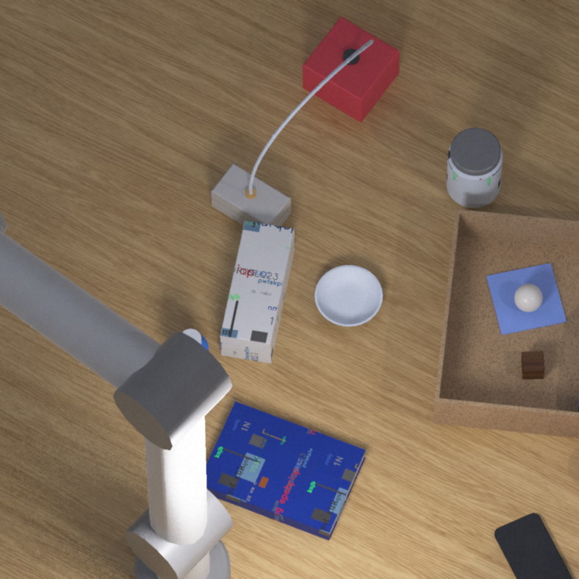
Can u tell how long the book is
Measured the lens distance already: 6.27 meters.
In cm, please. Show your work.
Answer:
Distance = 627.0 cm (from the question)
Opposite edges: (215, 445), (348, 495)
Span in the image = √((348 - 215)² + (495 - 445)²) = 142 px
Focal length ≈ 3970 px
Physical span = distance × span in the image / focal length = 627.0 × 142 / 3970 = 22.4 cm
